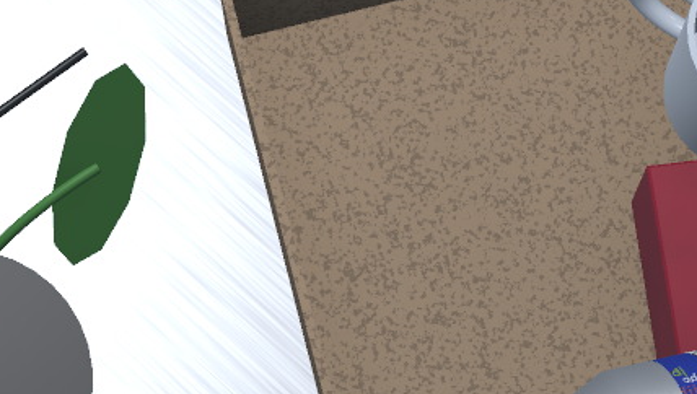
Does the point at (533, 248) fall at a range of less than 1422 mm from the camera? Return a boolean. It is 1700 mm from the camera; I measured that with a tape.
False
